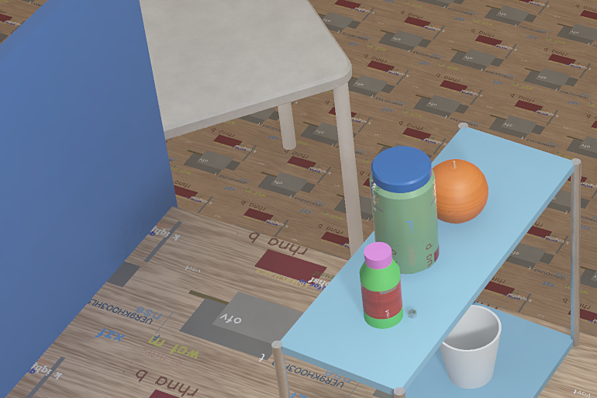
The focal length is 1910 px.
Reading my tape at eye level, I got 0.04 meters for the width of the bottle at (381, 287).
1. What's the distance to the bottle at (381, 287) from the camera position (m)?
The depth is 1.93 meters.
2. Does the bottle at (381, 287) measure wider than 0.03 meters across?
Yes.
